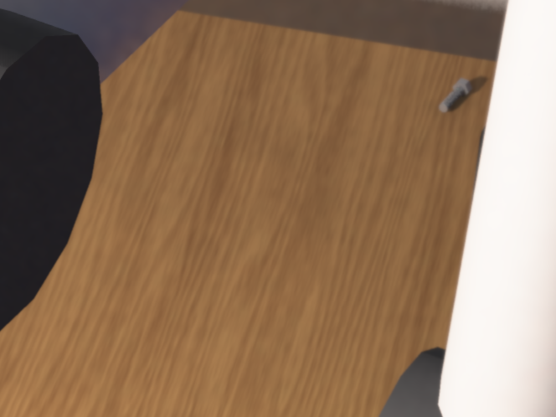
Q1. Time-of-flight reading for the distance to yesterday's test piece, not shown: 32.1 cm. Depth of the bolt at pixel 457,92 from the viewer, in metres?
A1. 2.111

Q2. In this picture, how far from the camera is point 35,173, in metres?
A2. 1.057

